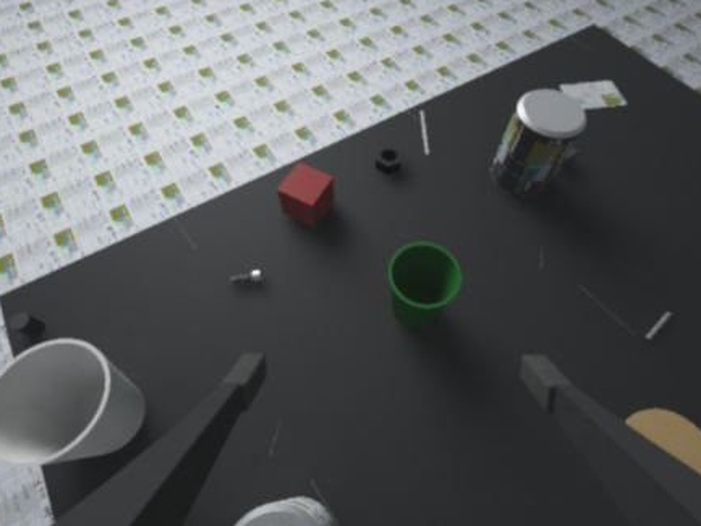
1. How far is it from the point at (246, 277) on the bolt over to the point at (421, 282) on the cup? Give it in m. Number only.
0.19
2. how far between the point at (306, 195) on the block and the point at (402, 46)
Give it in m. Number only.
2.03
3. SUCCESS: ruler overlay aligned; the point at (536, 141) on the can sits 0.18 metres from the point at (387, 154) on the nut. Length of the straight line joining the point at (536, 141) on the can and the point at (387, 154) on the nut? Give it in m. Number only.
0.18
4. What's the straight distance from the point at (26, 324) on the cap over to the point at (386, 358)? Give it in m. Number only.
0.34
